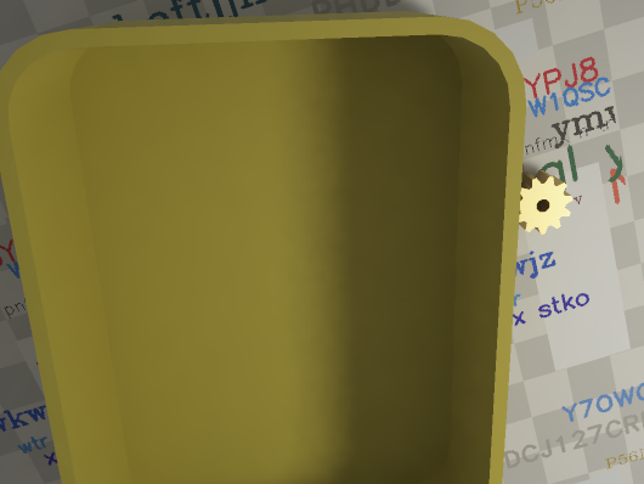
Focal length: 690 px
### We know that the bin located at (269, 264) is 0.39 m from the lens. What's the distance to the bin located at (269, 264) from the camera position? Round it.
0.39 m.

